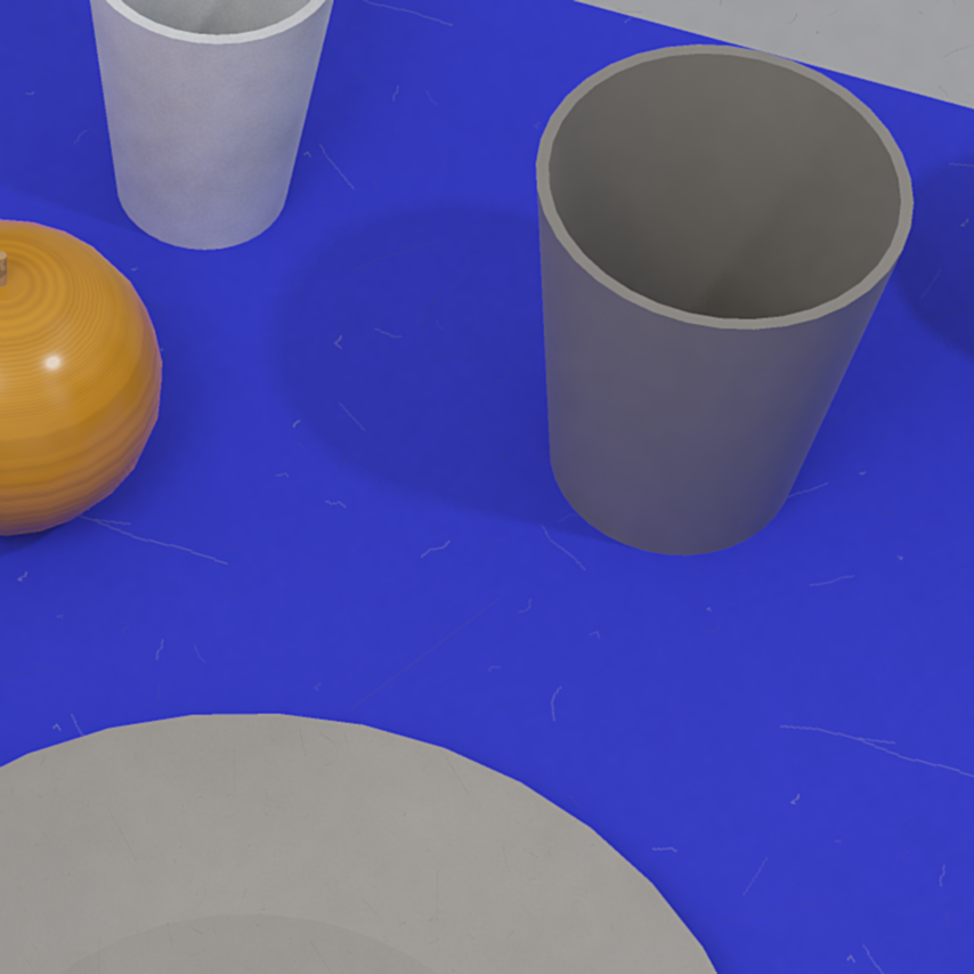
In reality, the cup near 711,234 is 85 mm wide.
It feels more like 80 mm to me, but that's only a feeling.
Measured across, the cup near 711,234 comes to 85 mm.
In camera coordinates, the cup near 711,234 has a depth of 1062 mm.
